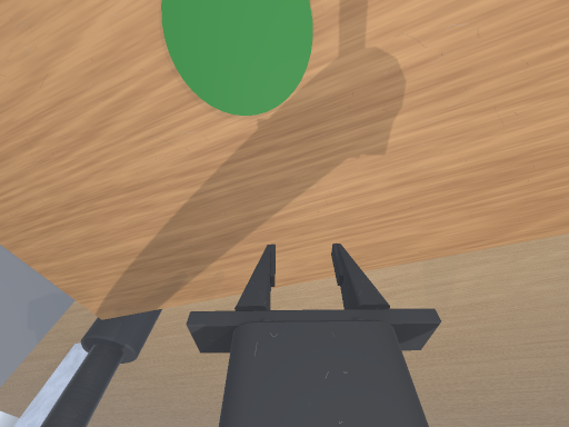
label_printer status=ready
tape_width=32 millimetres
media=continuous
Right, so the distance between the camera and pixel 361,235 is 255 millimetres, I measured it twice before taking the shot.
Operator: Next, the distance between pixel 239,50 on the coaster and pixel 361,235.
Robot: Approximately 192 millimetres
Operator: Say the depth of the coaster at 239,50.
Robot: Approximately 165 millimetres
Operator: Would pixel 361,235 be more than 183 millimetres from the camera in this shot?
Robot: Yep
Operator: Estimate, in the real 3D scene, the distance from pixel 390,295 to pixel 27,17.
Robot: Approximately 1396 millimetres
